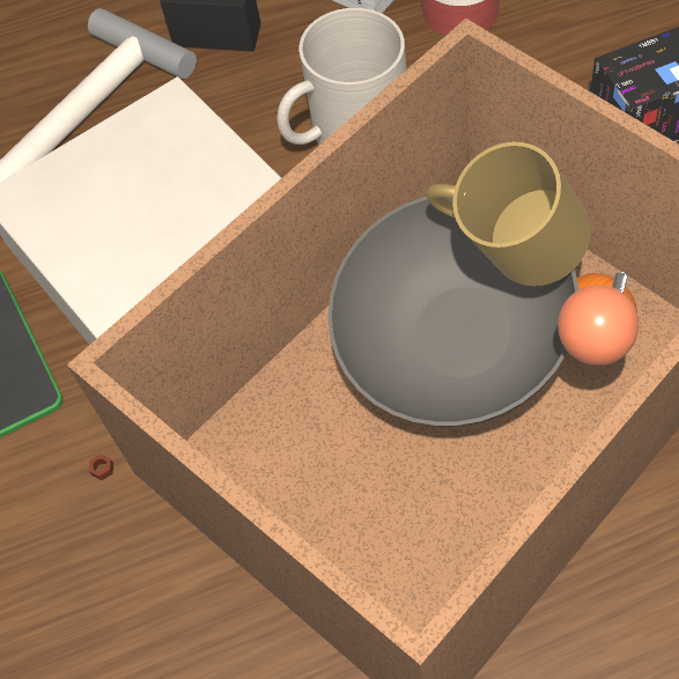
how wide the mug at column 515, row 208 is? 109 mm
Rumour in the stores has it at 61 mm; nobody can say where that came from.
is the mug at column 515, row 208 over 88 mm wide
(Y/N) Y
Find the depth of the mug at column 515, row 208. 880 mm
